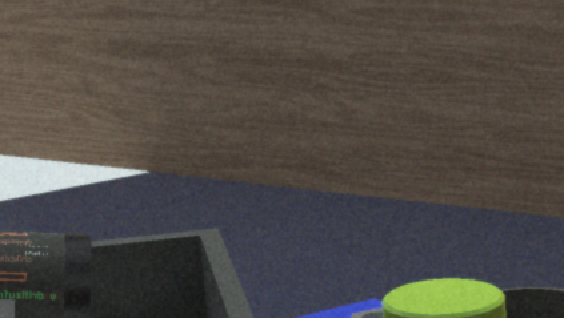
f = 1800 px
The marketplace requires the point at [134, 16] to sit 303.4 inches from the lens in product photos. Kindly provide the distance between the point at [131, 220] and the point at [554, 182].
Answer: approx. 49 inches
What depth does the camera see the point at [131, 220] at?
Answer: approx. 208.8 inches
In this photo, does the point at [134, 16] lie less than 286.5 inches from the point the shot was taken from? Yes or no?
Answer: yes
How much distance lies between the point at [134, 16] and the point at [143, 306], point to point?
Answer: approx. 184.7 inches
